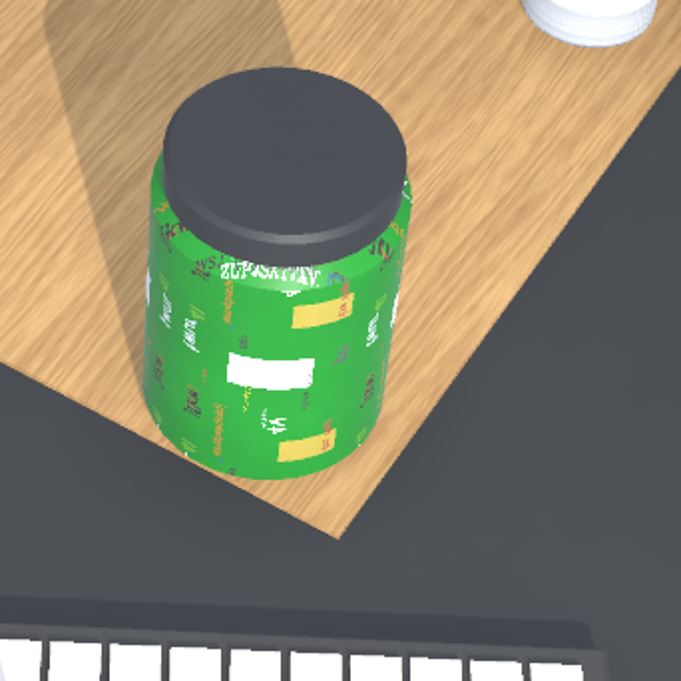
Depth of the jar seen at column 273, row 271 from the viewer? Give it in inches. About 32.3 inches
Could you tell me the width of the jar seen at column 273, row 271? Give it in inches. About 3.2 inches
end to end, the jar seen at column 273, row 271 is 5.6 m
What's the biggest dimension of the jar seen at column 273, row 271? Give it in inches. Roughly 5.6 inches. The 5.6 m figure must have the wrong number or unit.
